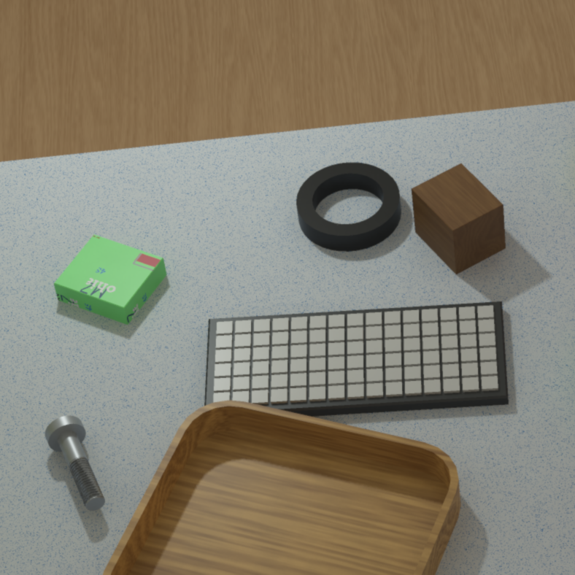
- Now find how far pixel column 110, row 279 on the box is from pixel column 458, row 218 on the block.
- 0.37 meters
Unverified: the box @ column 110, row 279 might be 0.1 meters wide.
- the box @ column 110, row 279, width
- 0.09 meters
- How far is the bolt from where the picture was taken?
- 2.32 meters
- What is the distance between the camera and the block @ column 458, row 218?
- 2.45 meters
